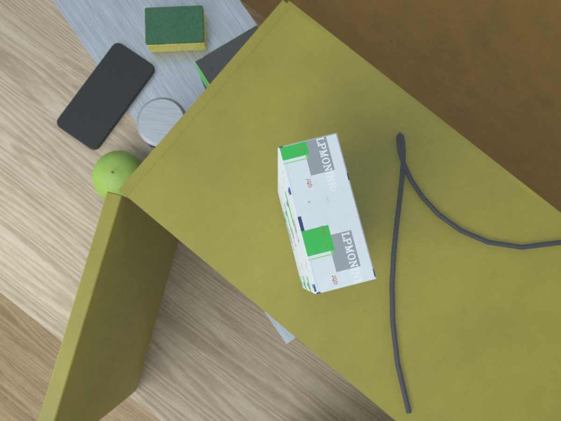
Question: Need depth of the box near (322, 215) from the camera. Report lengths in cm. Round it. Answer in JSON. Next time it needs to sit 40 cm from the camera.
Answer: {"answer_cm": 32}

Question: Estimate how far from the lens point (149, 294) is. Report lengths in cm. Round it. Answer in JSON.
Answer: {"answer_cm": 72}

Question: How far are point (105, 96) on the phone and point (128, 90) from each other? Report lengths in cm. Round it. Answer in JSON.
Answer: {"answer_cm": 3}

